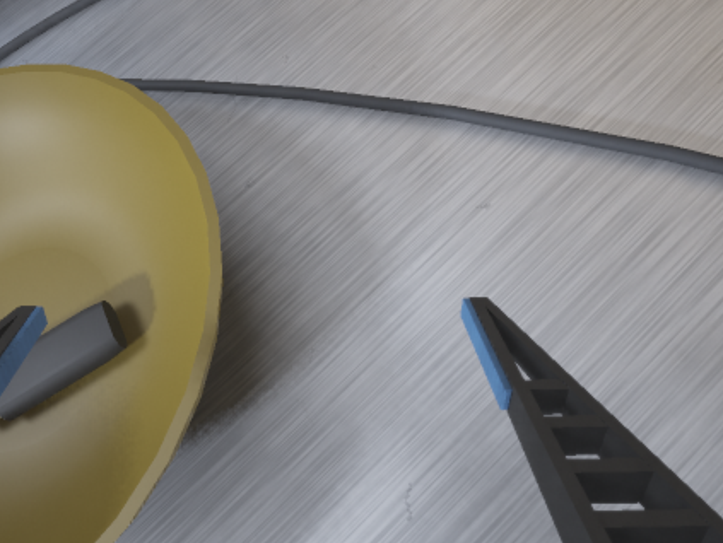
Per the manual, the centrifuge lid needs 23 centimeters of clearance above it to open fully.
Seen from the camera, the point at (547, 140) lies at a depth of 17 centimeters.
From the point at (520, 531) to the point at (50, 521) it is 12 centimeters.
